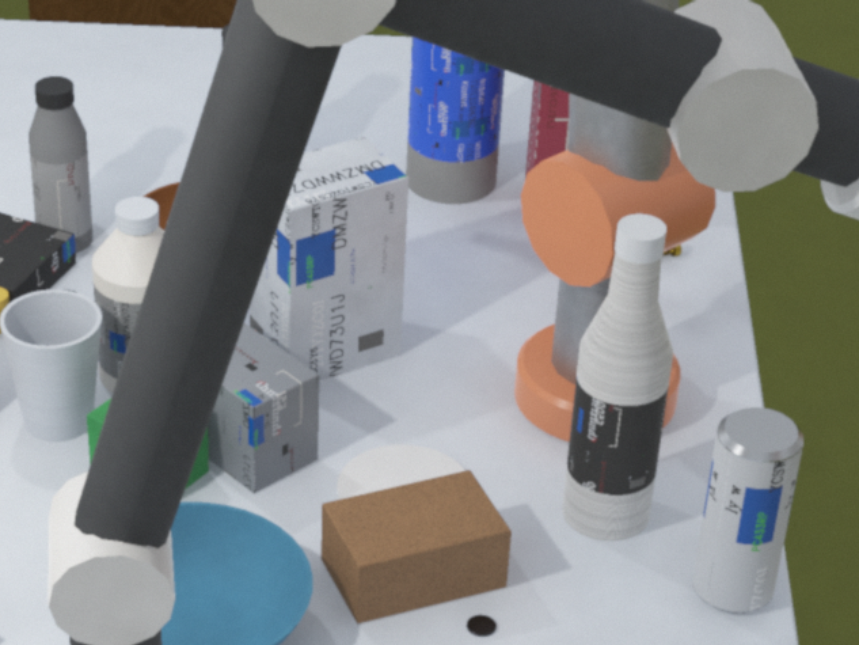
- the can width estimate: 0.05 m
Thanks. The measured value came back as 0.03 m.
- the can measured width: 0.03 m
